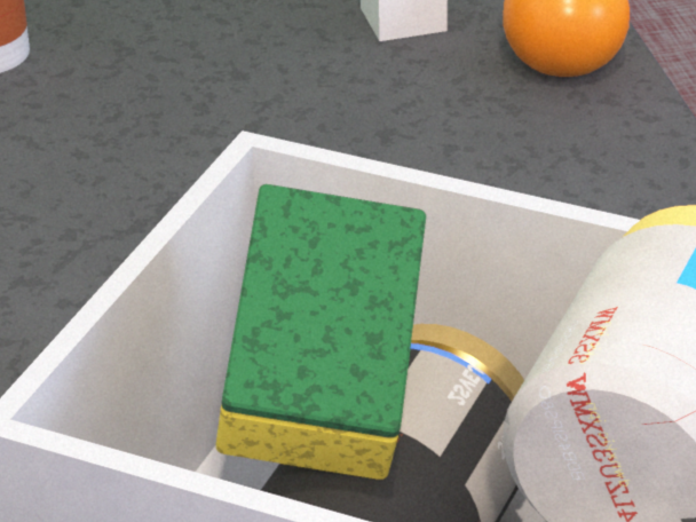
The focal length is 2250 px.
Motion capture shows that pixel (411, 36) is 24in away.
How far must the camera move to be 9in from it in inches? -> That comes to 15in.
